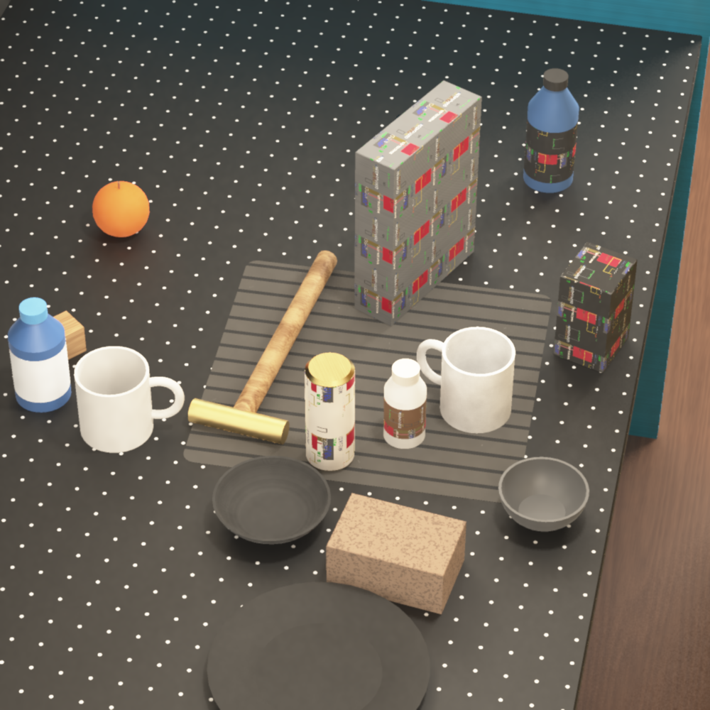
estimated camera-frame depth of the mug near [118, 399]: 2.44 meters.
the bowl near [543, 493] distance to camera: 2.44 meters.
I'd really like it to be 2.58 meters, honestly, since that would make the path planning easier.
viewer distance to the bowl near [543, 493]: 2.44 meters.
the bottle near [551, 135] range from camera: 2.77 meters.
